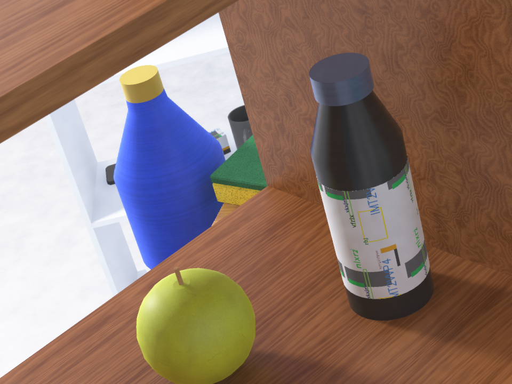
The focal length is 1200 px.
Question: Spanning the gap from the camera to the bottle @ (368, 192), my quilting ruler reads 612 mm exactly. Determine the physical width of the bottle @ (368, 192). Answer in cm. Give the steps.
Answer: Distance ~ 61.2 cm (from the question)
Opposite edges: (322, 197), (411, 175)
Apparent size = sqrt((411 - 322)**2 + (197 - 175)**2) = 92 px
Actual size = distance * apparent size / focal length = 61.2 * 92 / 1200 = 4.7 cm
